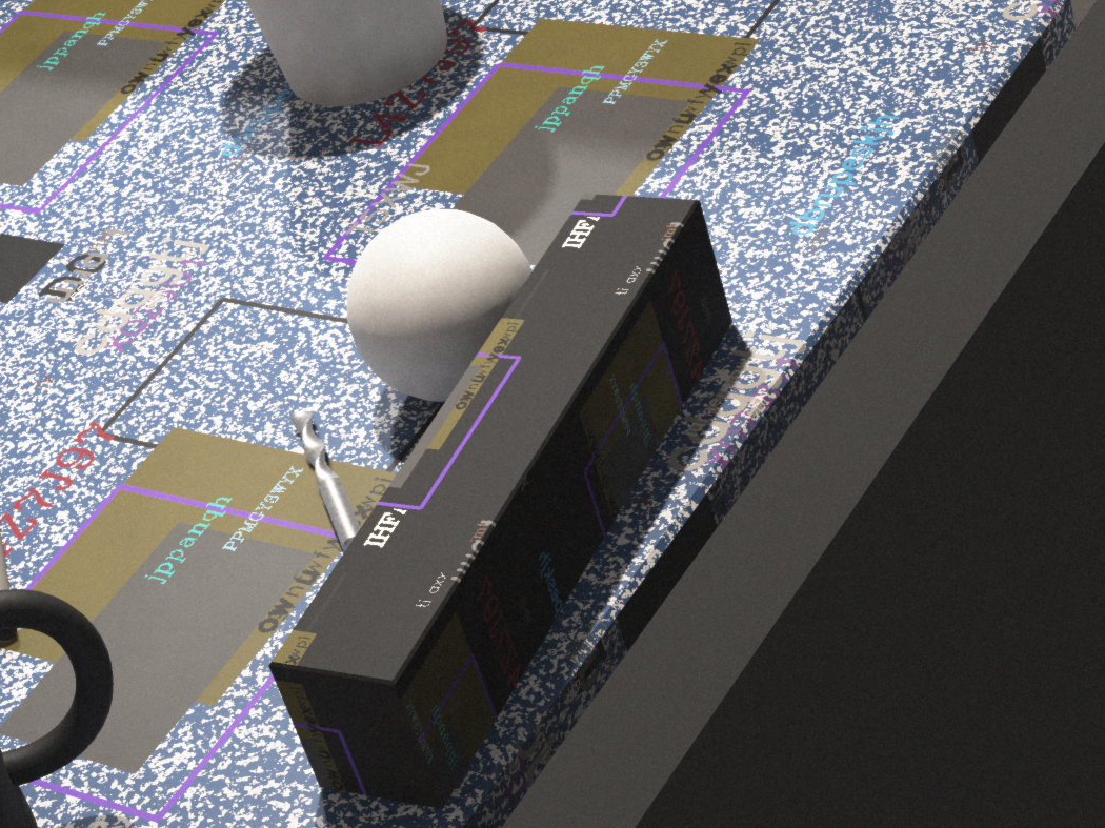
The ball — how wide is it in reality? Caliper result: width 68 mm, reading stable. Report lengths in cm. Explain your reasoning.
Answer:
Actual size = 6.8 cm (given)
No estimate is needed, so the answer is 6.8 cm.
